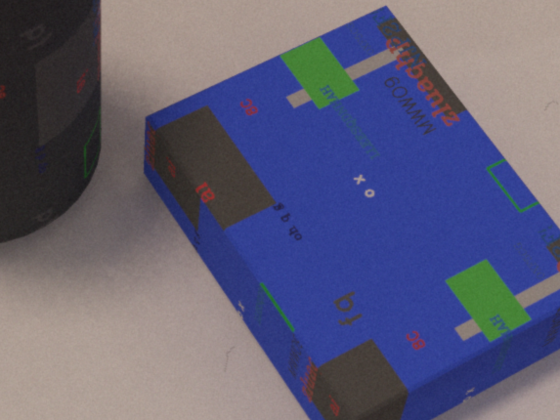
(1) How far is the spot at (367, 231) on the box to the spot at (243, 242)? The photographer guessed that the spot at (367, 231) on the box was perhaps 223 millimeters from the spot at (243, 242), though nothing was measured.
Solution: 29 millimeters.
